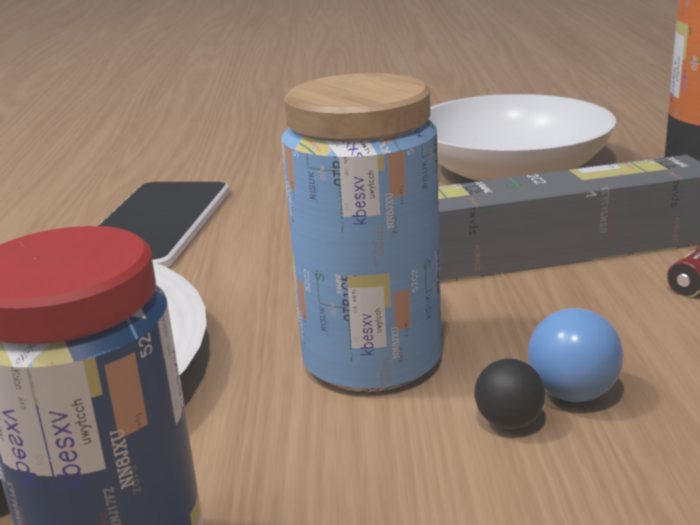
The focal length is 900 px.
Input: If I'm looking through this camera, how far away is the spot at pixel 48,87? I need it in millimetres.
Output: ~1084 mm
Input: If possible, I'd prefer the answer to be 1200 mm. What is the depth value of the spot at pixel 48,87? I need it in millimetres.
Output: ~1084 mm
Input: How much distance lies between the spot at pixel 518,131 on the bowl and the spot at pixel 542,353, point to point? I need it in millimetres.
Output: ~391 mm
